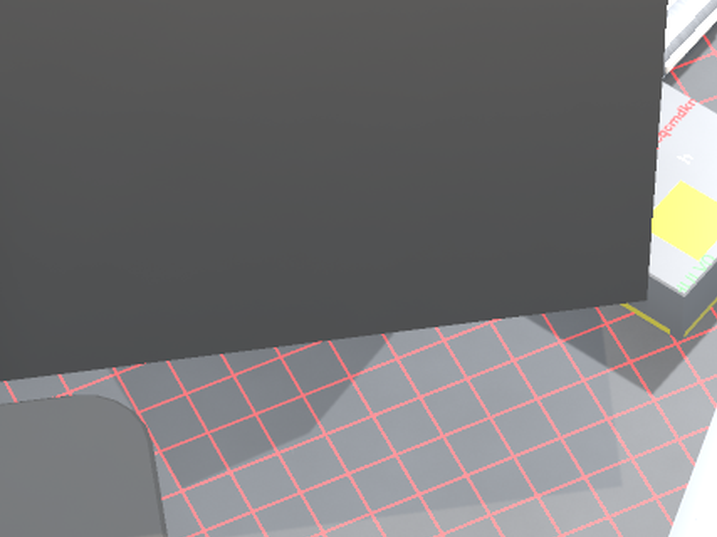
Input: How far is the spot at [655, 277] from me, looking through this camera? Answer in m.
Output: Approx. 2.12 meters
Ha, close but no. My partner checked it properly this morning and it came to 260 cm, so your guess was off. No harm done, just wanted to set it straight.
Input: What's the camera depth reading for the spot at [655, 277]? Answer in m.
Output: 2.6 meters
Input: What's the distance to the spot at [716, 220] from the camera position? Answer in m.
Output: Approx. 2.62 meters
